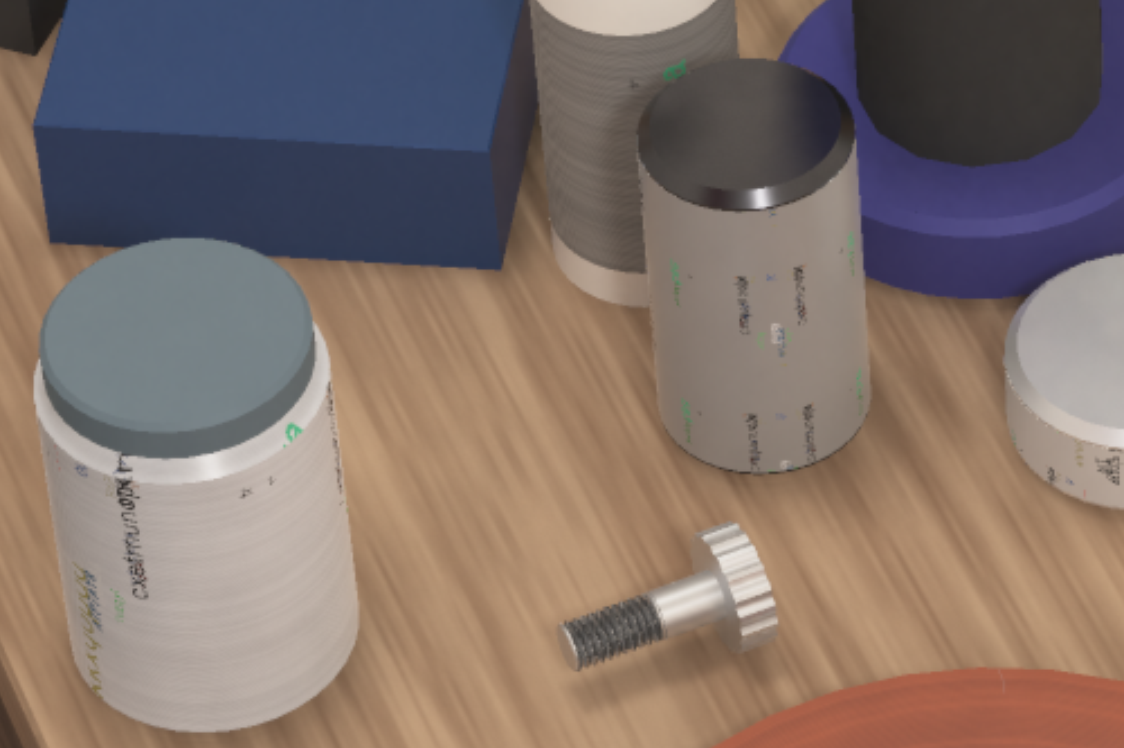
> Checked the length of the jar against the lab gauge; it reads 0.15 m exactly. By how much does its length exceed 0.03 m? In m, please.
0.12
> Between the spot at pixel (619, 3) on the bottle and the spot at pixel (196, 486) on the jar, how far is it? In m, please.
0.22
